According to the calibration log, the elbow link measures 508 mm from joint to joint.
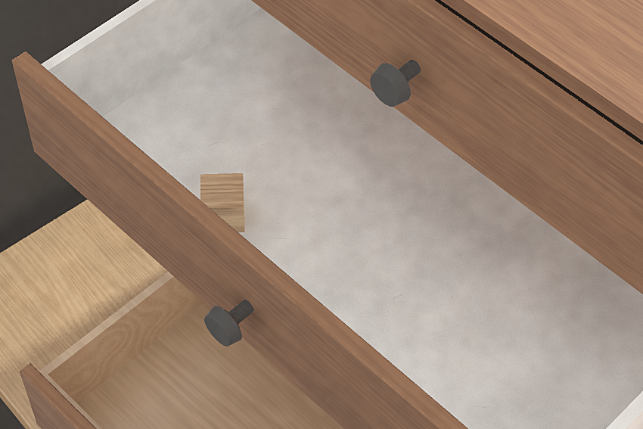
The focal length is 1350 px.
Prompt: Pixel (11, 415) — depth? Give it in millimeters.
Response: 1685 mm

